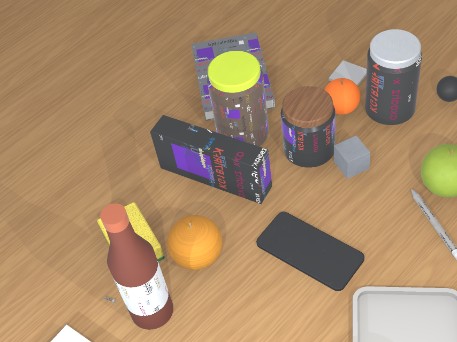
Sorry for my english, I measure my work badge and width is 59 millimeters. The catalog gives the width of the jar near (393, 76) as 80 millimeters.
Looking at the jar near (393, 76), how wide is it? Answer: 80 millimeters
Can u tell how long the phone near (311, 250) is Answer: 148 millimeters
